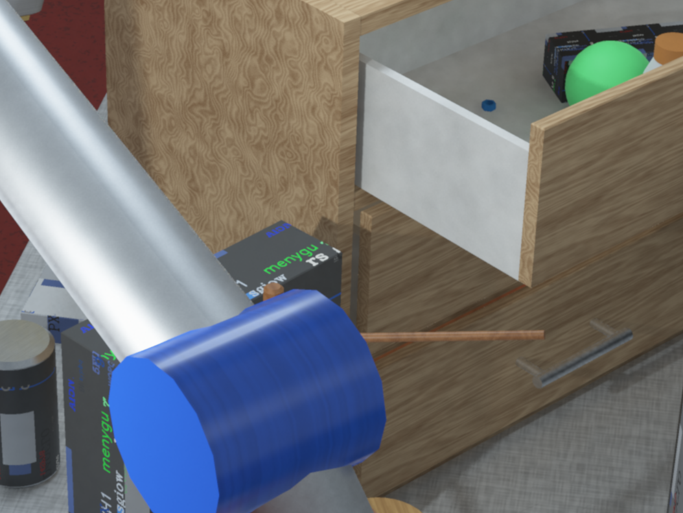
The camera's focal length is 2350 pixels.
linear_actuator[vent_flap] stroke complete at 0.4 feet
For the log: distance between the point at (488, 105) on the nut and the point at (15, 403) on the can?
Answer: My estimate is 1.4 feet.
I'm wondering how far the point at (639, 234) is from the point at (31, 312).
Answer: Just about 1.7 feet.
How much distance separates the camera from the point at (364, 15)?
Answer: Somewhere near 5.3 feet.
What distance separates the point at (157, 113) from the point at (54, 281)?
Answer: They're about 1 foot apart.
